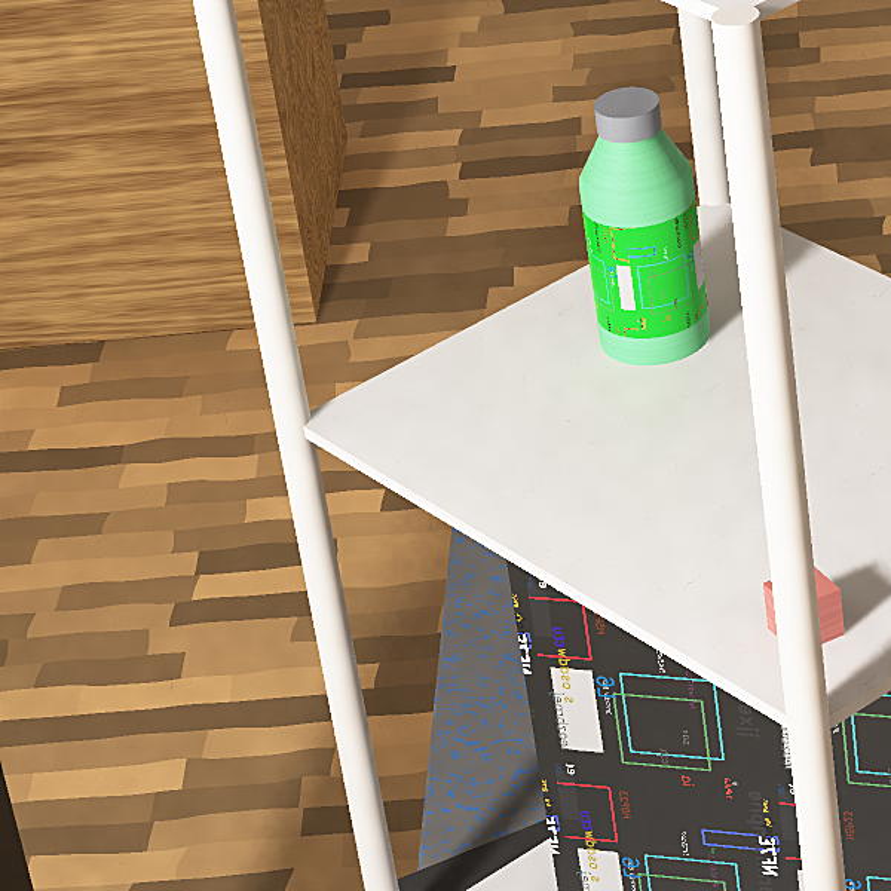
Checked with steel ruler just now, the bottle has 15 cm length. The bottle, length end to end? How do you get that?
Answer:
Physical span ≈ 15.0 cm (as stated)
No estimate is needed, so the answer is 15.0 cm.
